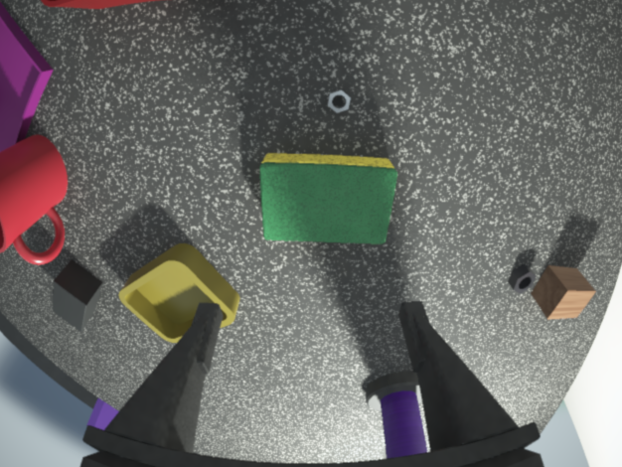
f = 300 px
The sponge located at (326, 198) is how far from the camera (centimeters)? ~18.6 cm
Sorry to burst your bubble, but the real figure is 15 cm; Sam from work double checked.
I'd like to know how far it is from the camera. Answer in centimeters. 15 cm
